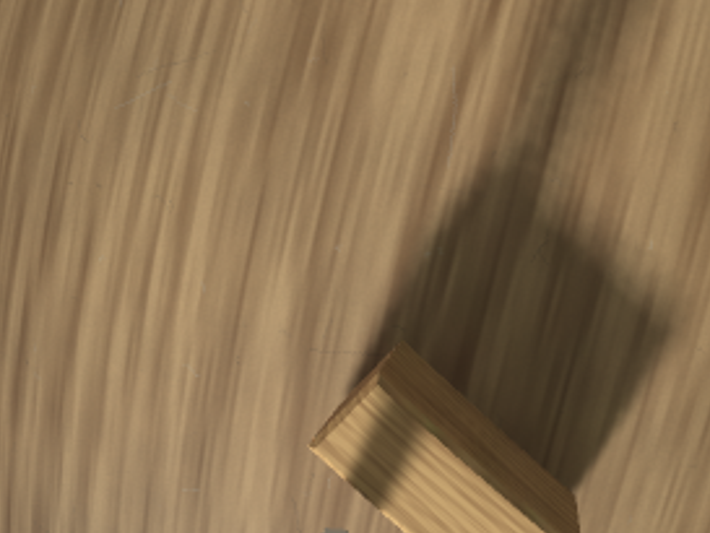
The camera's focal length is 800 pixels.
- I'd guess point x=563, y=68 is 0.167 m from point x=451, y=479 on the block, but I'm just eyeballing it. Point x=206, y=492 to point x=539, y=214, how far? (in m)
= 0.111
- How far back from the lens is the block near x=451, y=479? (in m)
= 0.156
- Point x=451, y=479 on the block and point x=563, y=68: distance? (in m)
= 0.092
